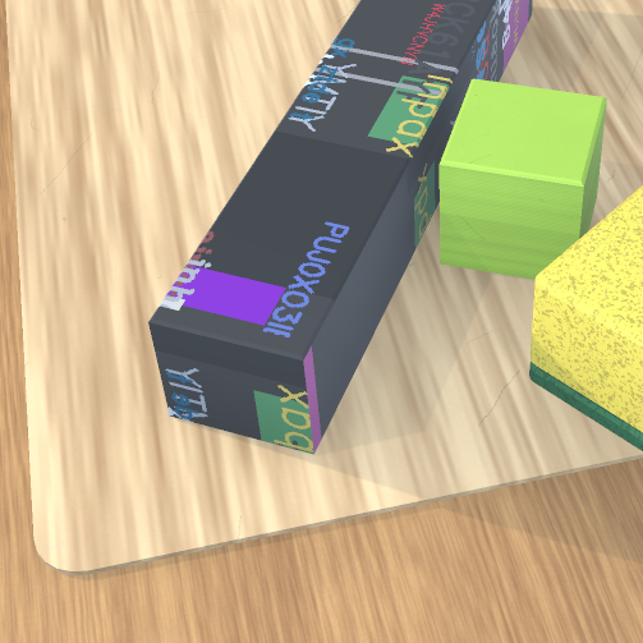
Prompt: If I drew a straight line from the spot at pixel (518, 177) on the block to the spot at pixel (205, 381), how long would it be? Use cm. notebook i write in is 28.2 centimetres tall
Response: 9.9 centimetres

